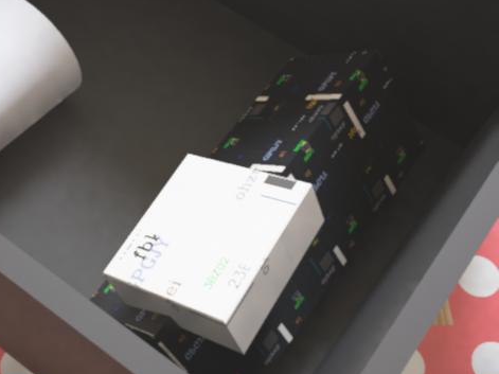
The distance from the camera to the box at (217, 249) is 0.33 m.
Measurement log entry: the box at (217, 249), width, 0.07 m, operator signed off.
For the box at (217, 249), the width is 0.07 m.
